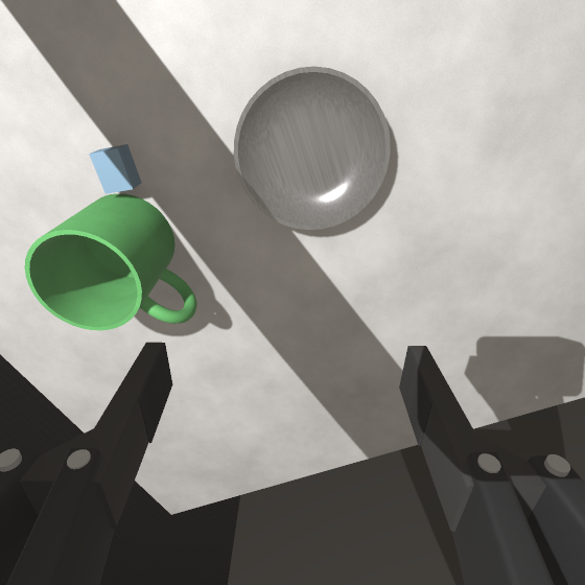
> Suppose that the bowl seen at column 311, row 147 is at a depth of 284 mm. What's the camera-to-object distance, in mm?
284
